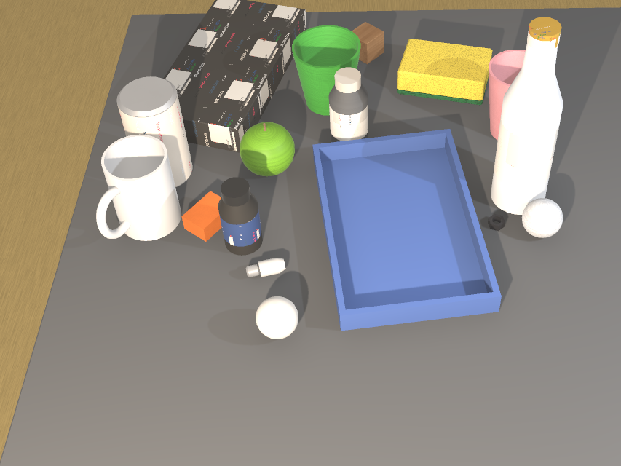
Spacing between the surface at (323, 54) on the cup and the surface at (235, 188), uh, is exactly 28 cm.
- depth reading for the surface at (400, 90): 117 cm
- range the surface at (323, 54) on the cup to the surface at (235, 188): 28 cm
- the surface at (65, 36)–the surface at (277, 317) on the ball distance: 213 cm
